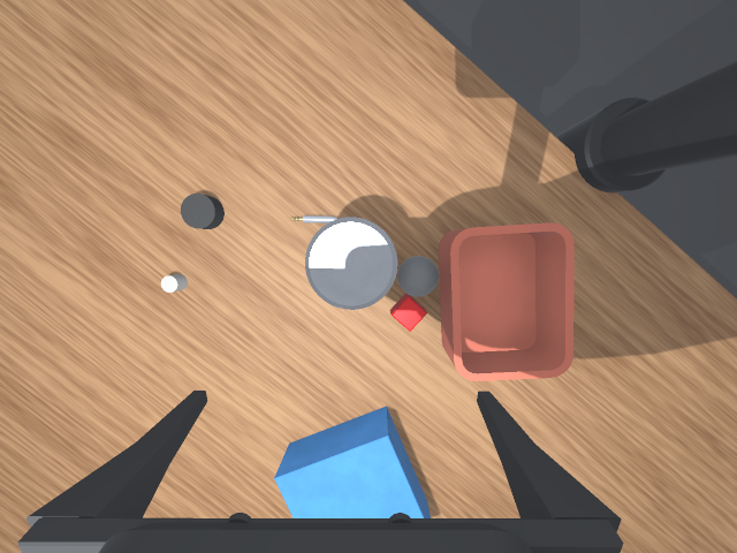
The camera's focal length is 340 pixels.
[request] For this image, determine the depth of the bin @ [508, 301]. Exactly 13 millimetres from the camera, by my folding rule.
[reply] It looks closer to 370 millimetres, so I'd double-check that 13 millimetres.
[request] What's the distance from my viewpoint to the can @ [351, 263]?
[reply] about 263 millimetres
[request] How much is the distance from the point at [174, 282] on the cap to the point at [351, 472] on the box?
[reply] about 271 millimetres
